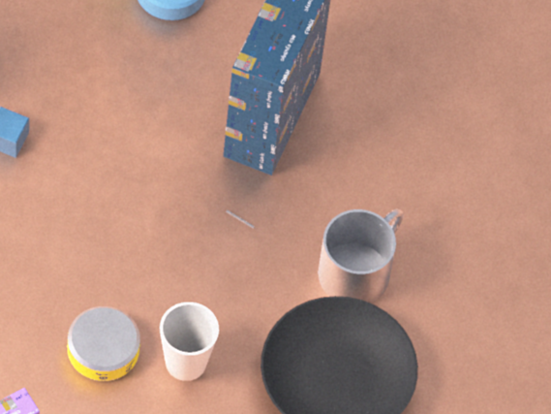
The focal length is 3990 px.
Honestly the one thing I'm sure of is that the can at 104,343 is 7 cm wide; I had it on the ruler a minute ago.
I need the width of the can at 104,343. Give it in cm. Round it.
7 cm.
